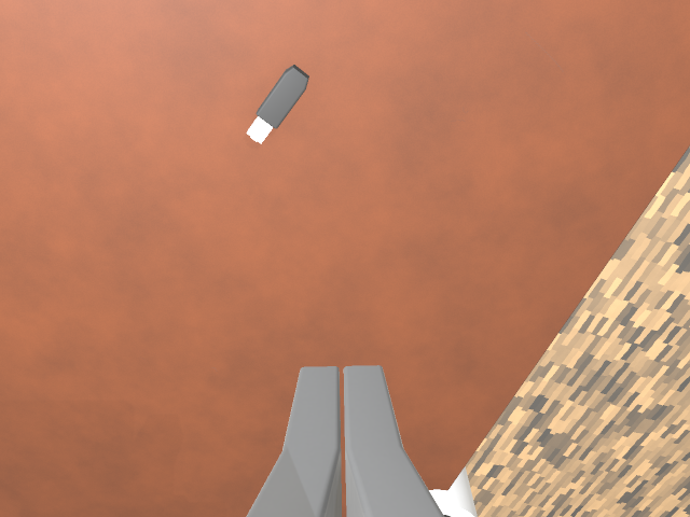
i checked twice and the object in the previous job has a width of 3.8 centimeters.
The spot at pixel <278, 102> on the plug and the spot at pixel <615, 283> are 116.9 centimeters apart.
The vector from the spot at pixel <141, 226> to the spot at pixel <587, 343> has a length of 125.3 centimeters.
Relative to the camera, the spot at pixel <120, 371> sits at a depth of 46.9 centimeters.
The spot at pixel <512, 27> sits 33.5 centimeters from the camera.
